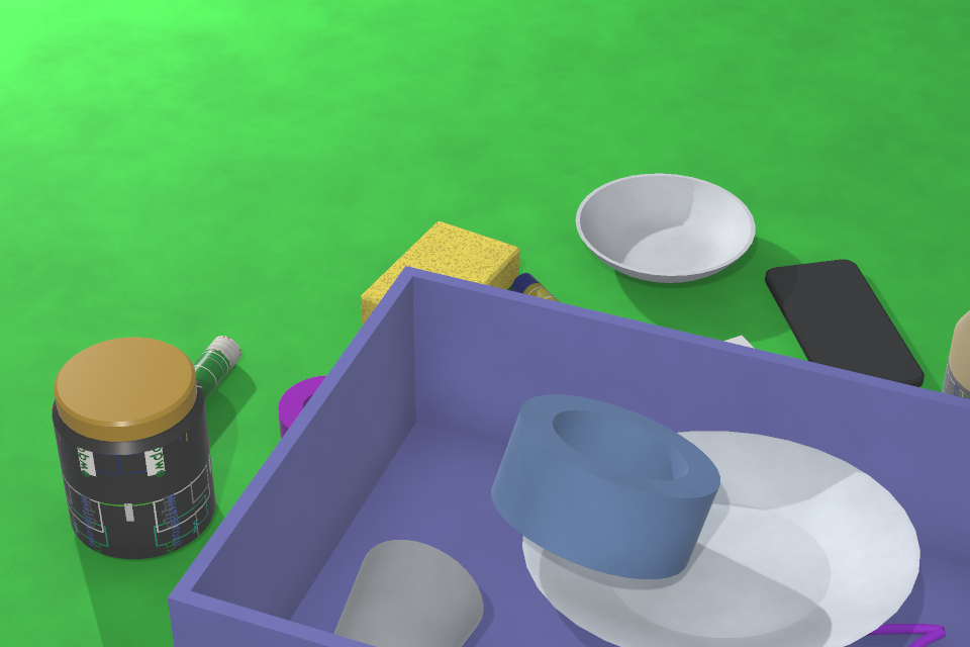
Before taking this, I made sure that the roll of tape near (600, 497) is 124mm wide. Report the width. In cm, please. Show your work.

Physical size ≈ 12.4 cm (your figure)
So the width is 12.4 cm.
